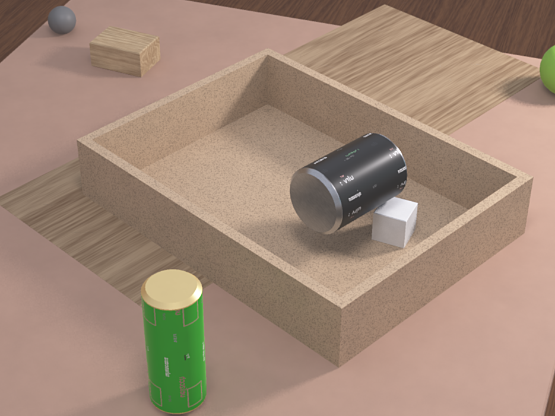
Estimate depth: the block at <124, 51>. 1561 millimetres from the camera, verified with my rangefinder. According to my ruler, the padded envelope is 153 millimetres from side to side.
The depth is 1561 millimetres.
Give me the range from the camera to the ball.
1650 millimetres from the camera.
